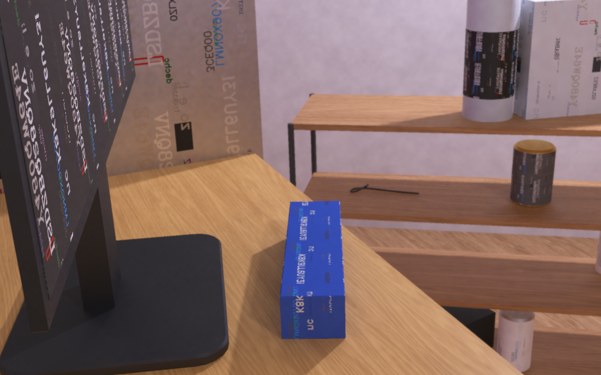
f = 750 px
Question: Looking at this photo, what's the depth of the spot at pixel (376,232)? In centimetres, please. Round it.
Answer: 294 cm

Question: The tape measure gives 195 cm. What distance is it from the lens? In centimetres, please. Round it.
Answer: 195 cm

